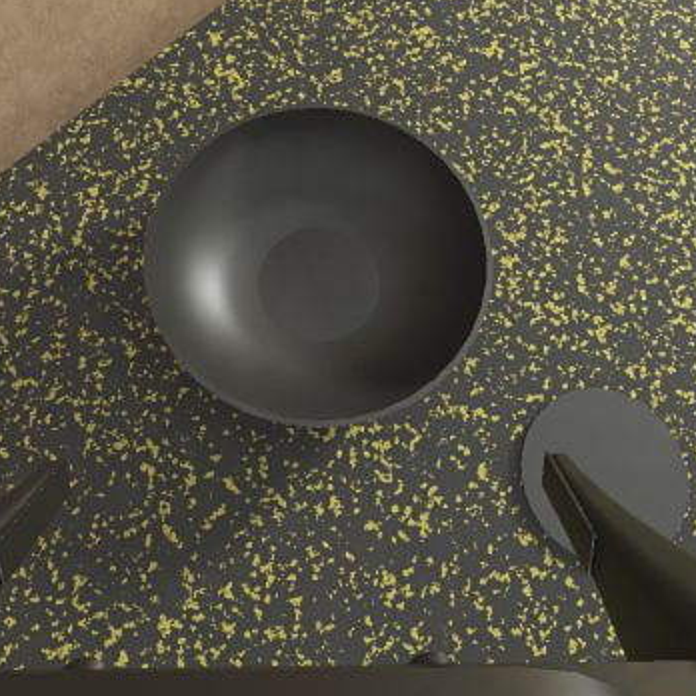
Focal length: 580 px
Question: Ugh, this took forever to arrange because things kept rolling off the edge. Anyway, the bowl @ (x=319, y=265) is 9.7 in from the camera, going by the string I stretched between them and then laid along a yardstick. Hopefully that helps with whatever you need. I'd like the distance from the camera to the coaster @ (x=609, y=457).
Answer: 9.3 in

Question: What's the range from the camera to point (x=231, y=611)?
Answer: 8.5 in

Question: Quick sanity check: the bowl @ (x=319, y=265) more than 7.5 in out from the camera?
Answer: Yes

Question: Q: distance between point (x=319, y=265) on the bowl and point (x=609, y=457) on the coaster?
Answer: 5.5 in

